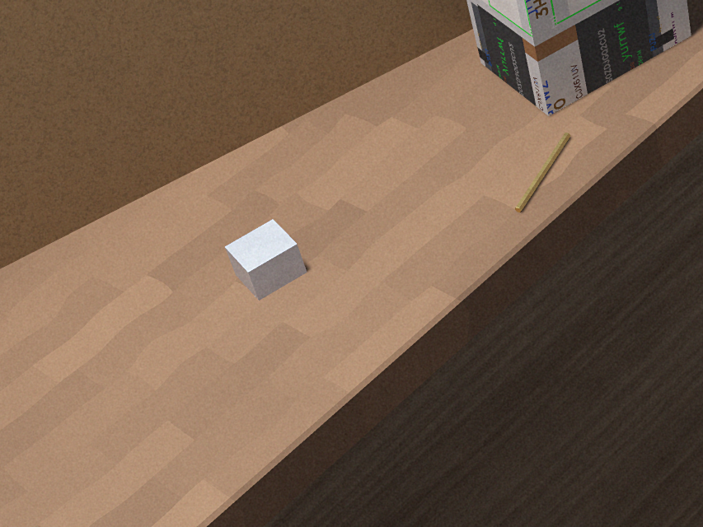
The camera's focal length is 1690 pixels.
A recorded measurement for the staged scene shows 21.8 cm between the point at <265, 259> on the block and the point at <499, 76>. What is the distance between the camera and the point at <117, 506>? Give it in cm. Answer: 90.2
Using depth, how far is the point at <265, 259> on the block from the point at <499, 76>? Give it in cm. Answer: 21.8
